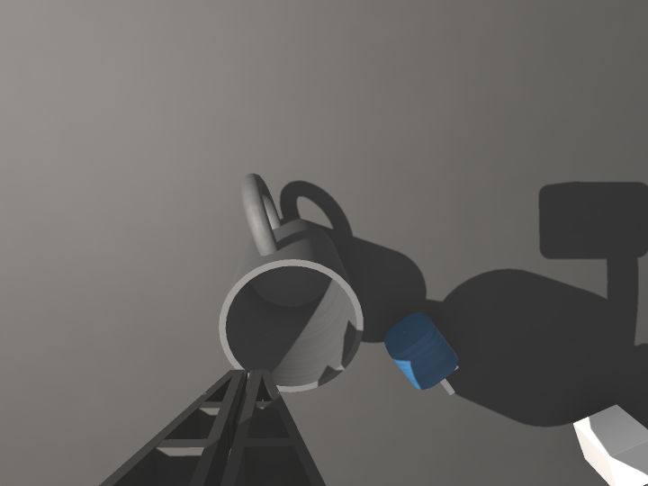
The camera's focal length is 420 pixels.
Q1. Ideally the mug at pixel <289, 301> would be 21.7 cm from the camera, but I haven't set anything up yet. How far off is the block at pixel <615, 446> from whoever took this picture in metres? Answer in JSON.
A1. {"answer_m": 0.308}

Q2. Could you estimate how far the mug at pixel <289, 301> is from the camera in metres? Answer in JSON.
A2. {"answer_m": 0.291}

